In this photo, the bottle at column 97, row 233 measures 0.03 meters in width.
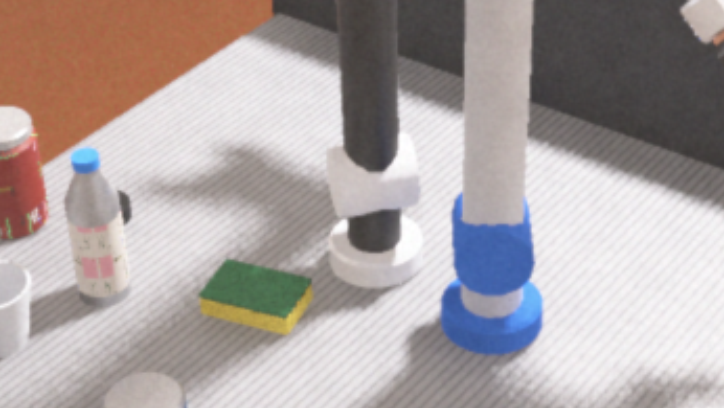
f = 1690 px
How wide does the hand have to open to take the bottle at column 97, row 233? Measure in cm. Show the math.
True span = 3.0 cm (as stated)
There's nothing to calculate: the width is 3.0 cm.
